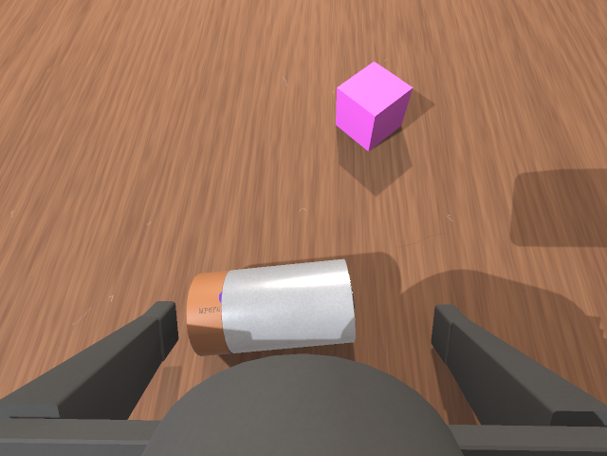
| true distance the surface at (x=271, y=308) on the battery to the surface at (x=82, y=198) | 0.139 metres |
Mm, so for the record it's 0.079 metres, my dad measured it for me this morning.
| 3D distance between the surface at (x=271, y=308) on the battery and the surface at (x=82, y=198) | 0.079 metres |
